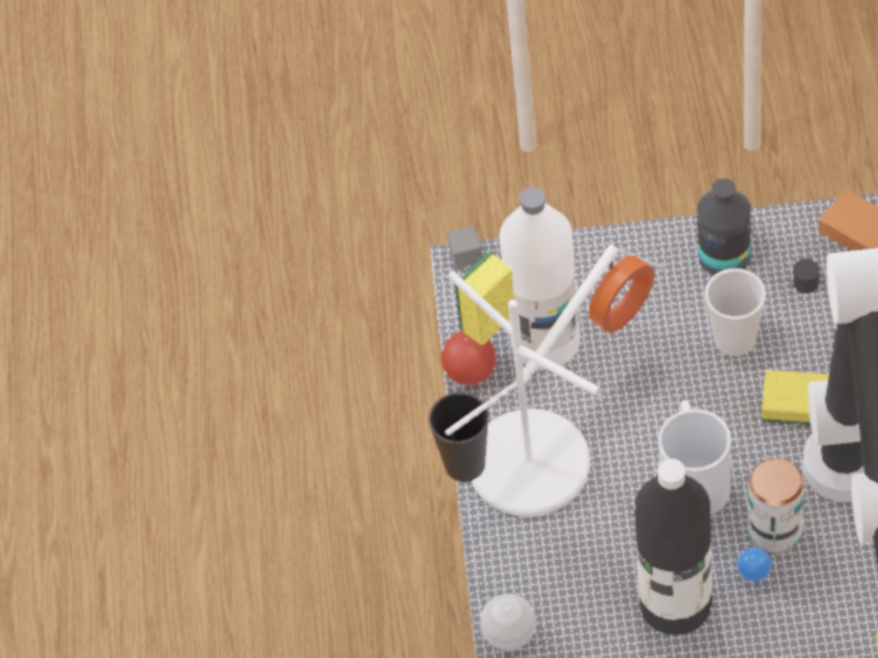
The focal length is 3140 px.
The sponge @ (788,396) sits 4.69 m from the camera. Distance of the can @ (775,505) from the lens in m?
4.46
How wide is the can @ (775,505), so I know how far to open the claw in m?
0.07
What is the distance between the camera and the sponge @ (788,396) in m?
4.69
